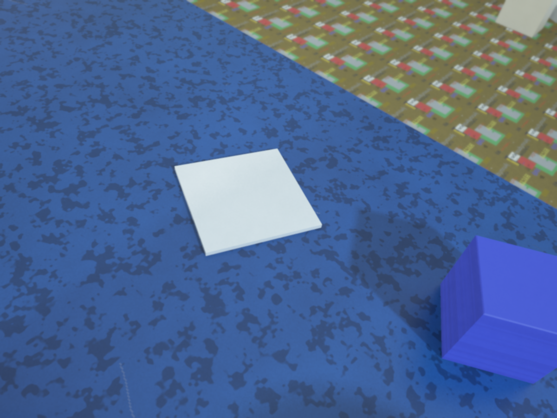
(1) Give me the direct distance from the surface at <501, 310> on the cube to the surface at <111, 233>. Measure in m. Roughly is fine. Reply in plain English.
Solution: About 0.16 m.
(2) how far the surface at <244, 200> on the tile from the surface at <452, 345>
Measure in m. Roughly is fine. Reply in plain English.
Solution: My estimate is 0.11 m.
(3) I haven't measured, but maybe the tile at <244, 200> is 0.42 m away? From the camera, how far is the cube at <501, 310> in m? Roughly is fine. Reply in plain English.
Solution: Roughly 0.15 m from the viewpoint.
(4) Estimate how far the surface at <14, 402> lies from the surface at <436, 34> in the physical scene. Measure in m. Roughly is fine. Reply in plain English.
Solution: 2.37 m
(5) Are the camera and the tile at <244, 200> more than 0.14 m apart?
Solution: Yes.
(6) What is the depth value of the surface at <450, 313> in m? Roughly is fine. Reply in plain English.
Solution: Estimated at 0.18 m.
